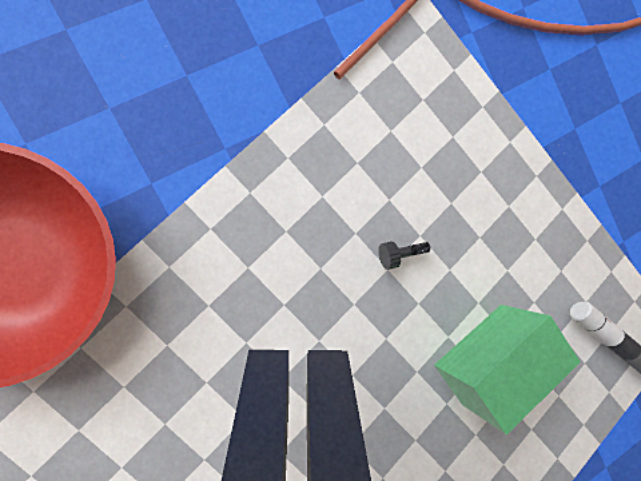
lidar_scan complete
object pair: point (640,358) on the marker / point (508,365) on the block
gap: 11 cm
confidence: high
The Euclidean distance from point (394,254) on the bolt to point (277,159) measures 7.5 cm.
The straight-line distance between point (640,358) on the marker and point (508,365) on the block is 11 cm.
